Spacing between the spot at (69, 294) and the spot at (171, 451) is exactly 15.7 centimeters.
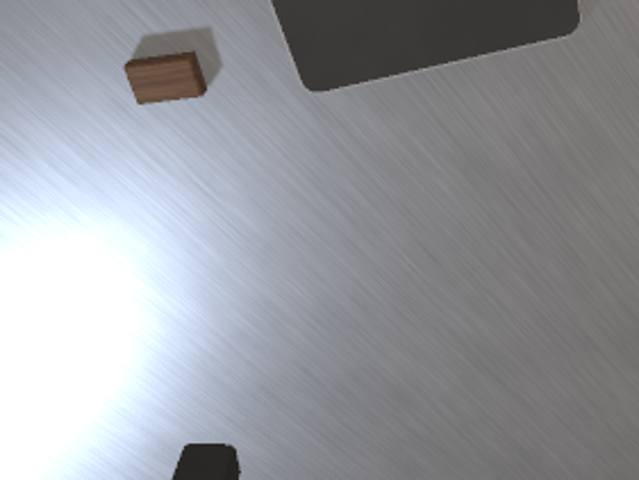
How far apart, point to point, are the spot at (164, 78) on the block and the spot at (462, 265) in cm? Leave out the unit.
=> 20.6
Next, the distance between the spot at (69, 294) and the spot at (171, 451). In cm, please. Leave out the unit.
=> 15.7
